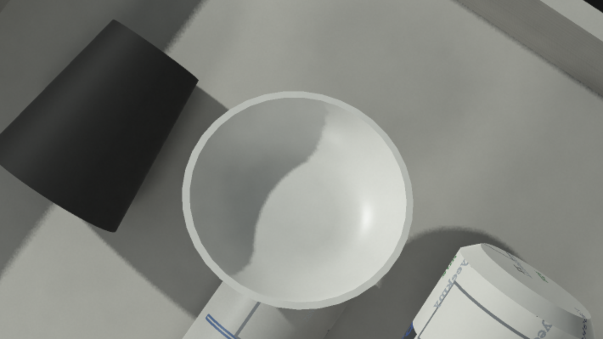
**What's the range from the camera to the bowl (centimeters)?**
41.8 centimeters

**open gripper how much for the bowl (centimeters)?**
9.6 centimeters

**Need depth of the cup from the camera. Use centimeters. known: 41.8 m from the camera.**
41.8 m can't be right. It looks like about 41.8 centimeters.

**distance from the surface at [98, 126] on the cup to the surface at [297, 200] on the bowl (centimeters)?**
9.3 centimeters

